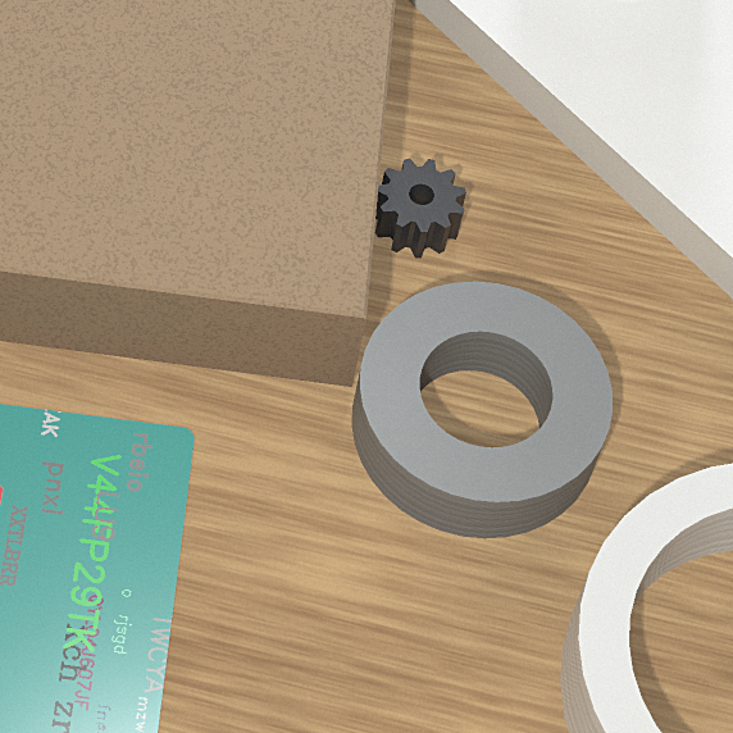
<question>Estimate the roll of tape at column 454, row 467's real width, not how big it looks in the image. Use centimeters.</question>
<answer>5.9</answer>
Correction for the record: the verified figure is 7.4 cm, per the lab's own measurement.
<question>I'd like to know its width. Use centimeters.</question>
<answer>7.4</answer>
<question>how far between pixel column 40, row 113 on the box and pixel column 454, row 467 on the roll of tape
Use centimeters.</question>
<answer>16.7</answer>
